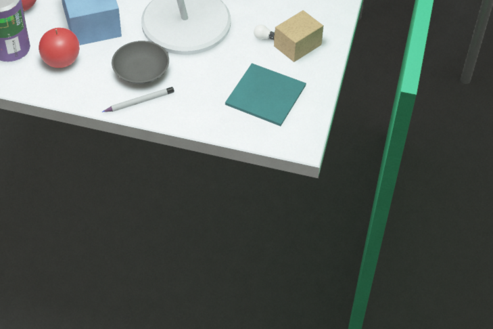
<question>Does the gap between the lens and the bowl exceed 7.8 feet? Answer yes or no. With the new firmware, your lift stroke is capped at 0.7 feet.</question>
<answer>no</answer>
